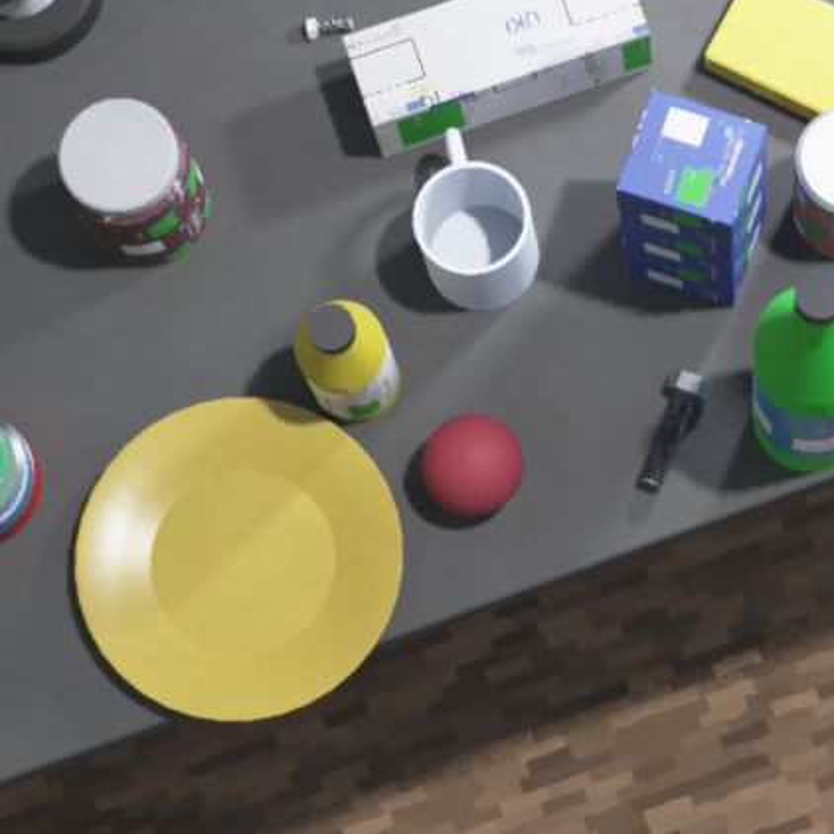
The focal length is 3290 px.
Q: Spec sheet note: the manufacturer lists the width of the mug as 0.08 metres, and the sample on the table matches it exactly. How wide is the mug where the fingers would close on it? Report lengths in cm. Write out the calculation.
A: Real size = 8.0 cm (as stated)
Answer: 8.0 cm
